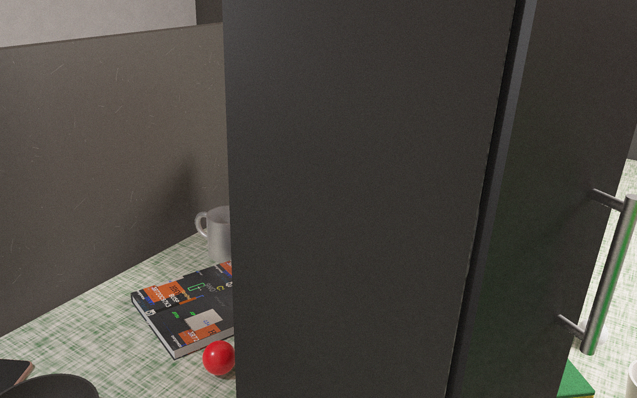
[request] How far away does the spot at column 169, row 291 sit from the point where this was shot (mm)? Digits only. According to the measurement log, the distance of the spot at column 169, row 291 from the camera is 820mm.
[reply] 820
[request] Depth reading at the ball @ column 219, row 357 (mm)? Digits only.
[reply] 665
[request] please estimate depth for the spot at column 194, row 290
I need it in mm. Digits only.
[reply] 825
